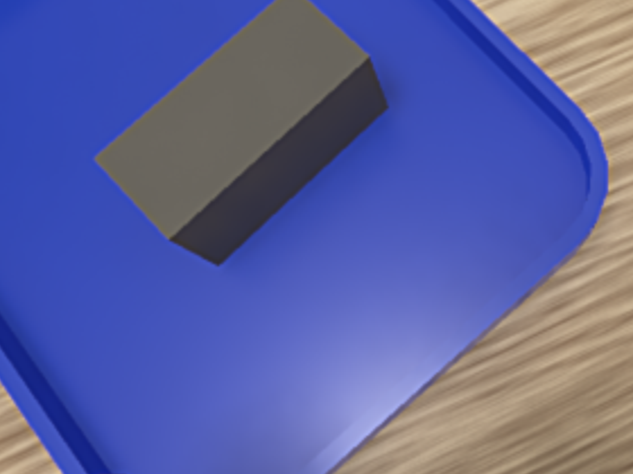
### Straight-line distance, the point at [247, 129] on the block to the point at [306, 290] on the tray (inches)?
~1.9 in

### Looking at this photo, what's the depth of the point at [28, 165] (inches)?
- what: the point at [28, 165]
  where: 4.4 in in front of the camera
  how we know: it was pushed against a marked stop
4.4 in

